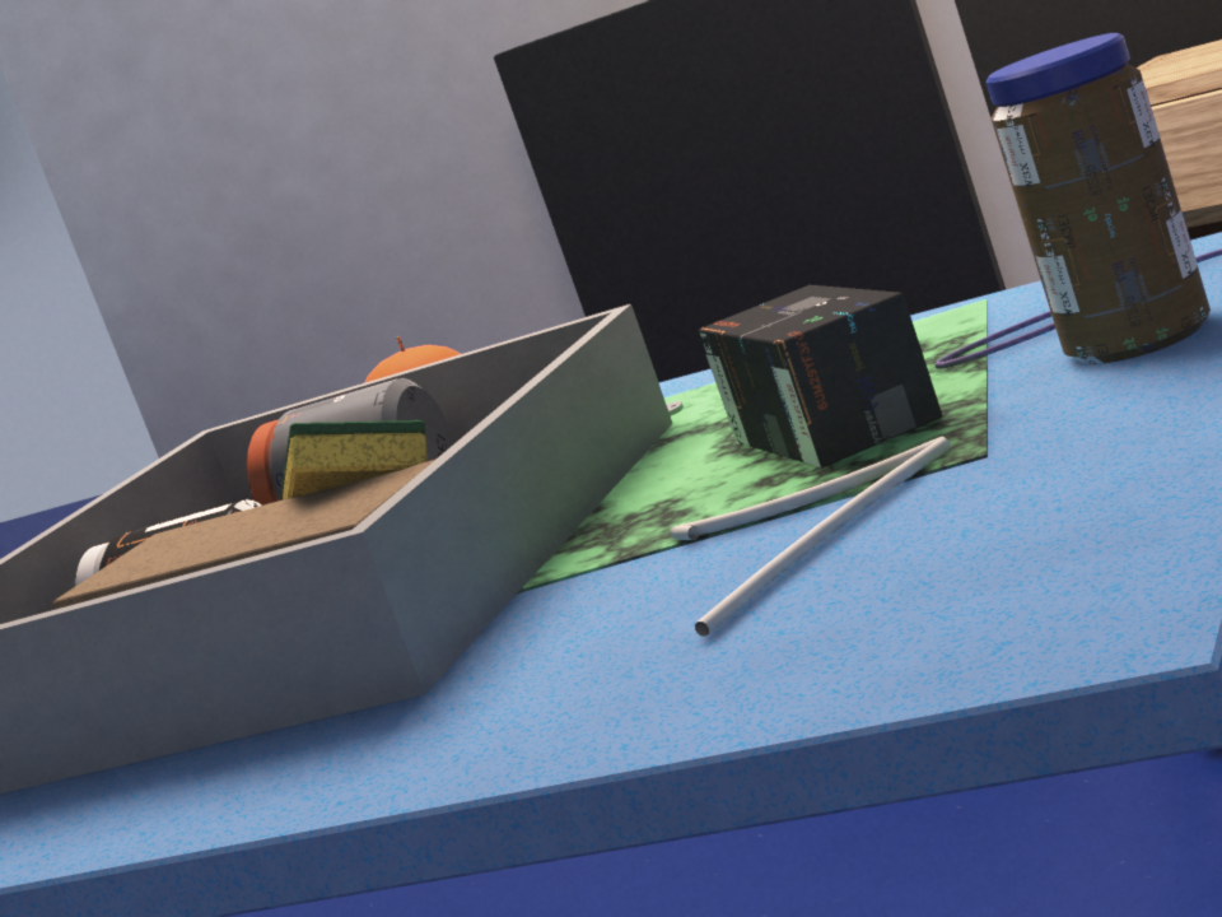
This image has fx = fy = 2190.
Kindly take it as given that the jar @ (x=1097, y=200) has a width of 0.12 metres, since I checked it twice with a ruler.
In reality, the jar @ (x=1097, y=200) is 0.12 metres wide.
